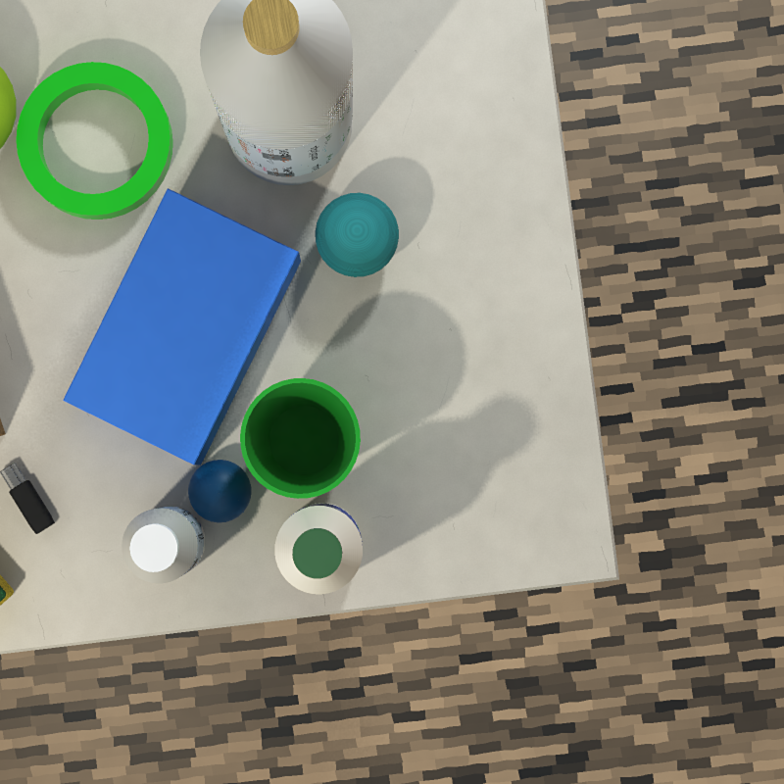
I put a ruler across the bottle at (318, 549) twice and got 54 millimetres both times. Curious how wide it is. The true width of the bottle at (318, 549) is 54 millimetres.
